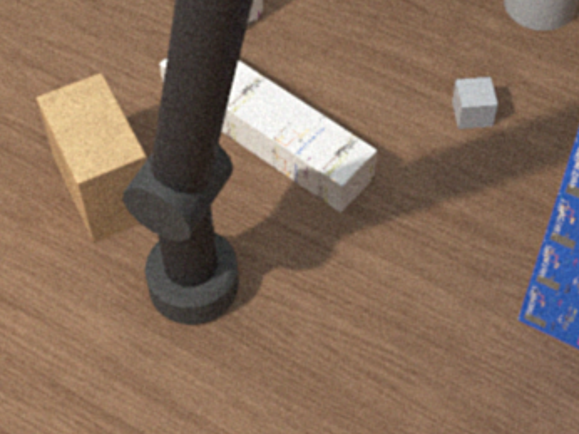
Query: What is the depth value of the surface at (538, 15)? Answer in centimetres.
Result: 100.5 centimetres
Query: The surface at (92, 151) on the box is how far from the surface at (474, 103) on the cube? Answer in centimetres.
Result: 31.7 centimetres
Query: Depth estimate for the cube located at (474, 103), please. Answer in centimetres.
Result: 93.8 centimetres
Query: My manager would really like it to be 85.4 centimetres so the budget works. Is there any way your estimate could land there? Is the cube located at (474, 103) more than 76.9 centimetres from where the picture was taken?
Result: Yes
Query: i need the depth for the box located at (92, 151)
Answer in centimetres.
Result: 84.7 centimetres
